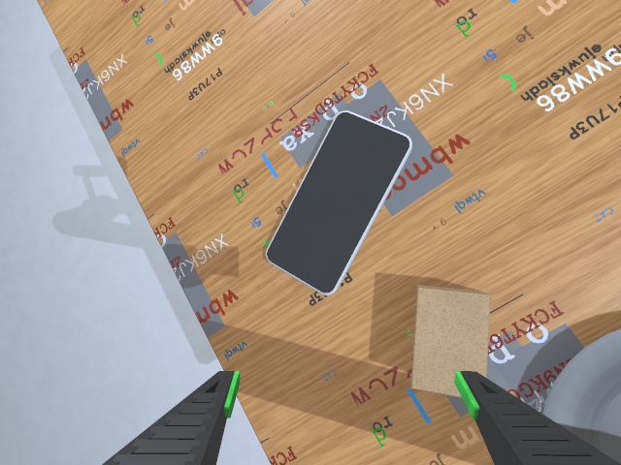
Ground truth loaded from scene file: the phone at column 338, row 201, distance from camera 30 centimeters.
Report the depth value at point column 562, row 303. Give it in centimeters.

25.6 centimeters

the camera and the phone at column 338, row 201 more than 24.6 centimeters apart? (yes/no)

Yes

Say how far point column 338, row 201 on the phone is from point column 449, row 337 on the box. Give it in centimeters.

13.2 centimeters

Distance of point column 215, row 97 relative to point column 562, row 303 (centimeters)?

33.8 centimeters

